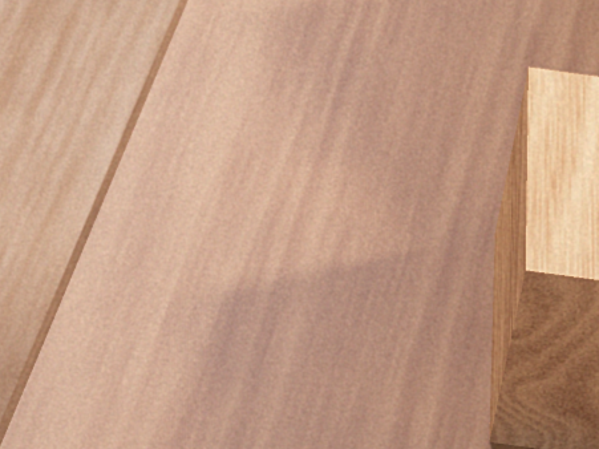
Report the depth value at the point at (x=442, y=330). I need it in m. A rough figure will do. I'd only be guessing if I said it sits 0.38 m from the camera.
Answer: ~0.5 m
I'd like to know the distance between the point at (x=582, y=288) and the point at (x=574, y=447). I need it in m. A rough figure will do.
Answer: ~0.03 m
